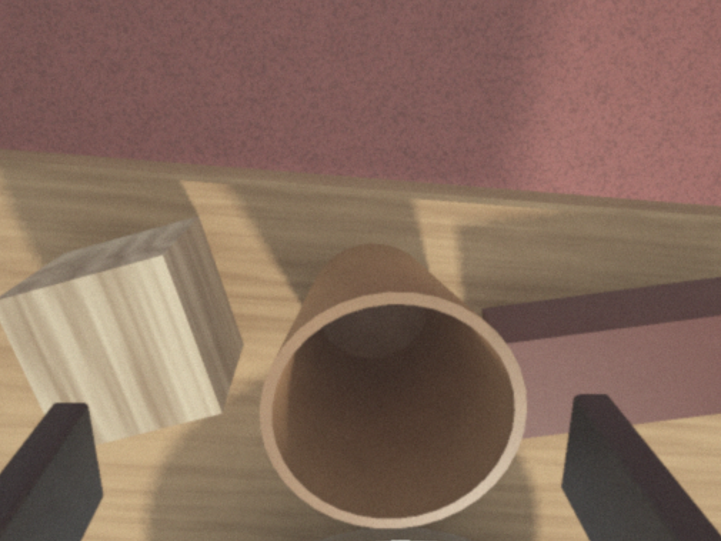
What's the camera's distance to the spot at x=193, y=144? 97.5 cm
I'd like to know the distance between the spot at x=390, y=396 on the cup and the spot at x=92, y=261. 10.8 cm
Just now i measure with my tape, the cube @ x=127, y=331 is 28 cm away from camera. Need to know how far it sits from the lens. 28 cm
